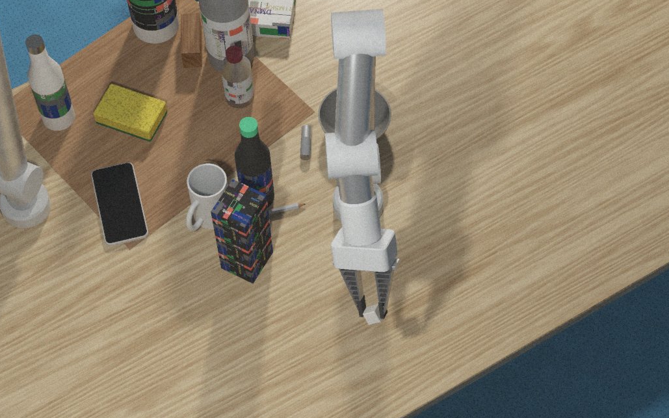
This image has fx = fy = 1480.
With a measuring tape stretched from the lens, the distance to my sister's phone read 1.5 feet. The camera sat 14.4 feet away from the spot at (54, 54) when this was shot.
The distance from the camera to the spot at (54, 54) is 14.4 feet.
